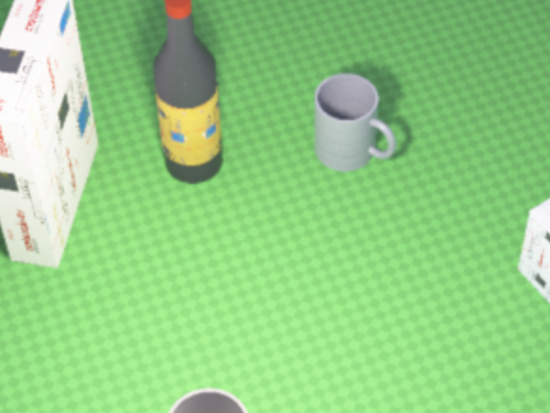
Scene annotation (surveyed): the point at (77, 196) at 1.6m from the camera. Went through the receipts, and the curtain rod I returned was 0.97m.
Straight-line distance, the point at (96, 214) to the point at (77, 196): 0.03m.
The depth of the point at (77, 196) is 1.6m.
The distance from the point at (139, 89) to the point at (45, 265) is 0.25m.
